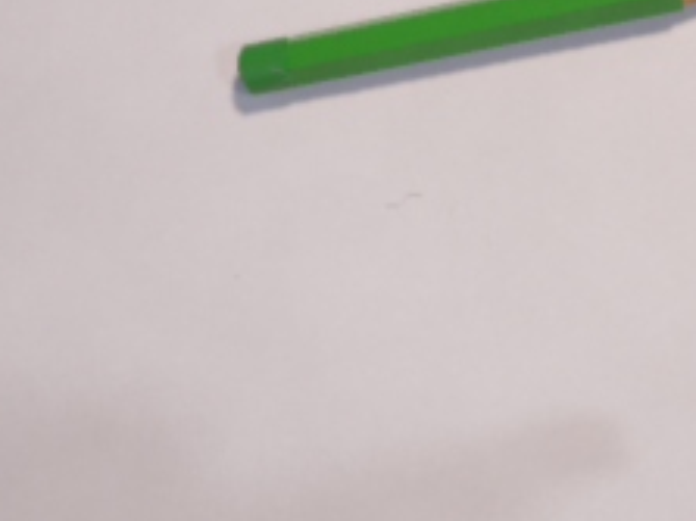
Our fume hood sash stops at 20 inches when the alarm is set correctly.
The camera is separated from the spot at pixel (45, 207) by 8.3 inches.
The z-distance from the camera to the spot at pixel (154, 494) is 7.9 inches.
